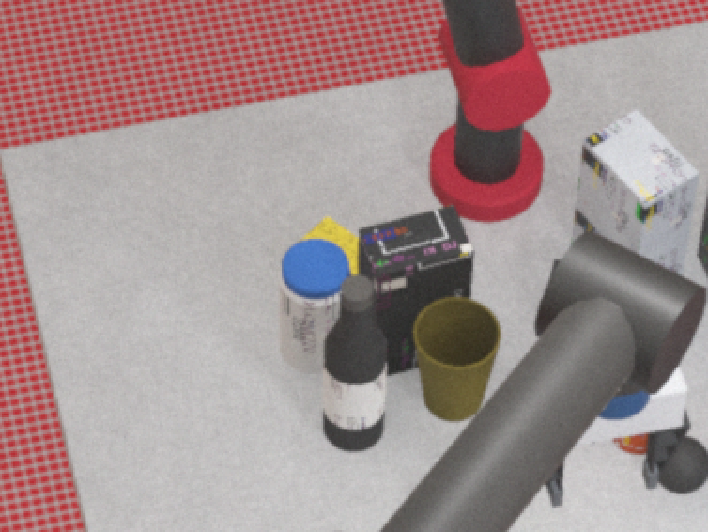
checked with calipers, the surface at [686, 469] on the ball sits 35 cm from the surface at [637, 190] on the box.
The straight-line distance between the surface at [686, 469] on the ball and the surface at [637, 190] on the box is 35 cm.
